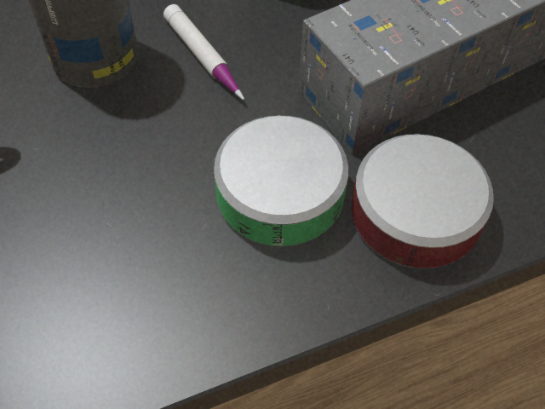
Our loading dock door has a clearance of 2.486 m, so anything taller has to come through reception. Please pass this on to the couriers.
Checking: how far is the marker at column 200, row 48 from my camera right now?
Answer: Looks like 0.513 m.
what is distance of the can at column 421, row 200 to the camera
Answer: Its depth is about 0.414 m.
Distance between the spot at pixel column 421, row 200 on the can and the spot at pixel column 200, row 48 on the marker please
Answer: Just about 0.209 m.
